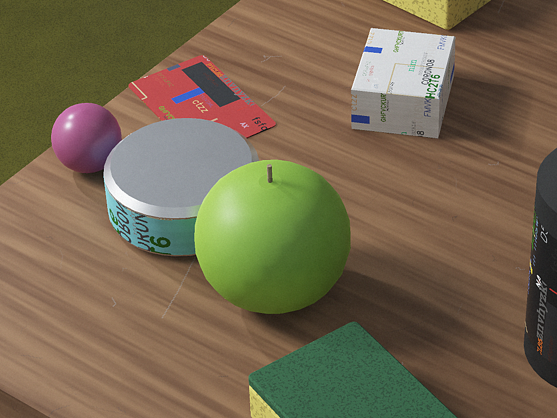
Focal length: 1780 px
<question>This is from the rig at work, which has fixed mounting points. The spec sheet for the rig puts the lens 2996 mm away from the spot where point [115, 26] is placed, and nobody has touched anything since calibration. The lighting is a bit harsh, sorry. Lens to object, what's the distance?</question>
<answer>2996 mm</answer>
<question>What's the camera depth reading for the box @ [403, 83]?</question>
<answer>1240 mm</answer>
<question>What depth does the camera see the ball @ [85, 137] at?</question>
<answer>1200 mm</answer>
